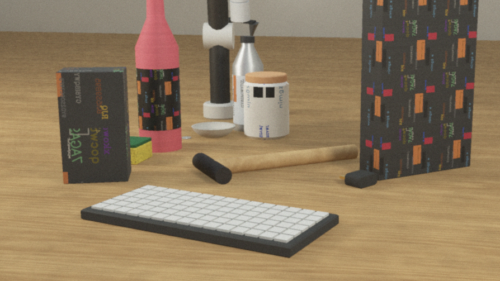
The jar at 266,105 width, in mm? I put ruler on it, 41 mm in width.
41
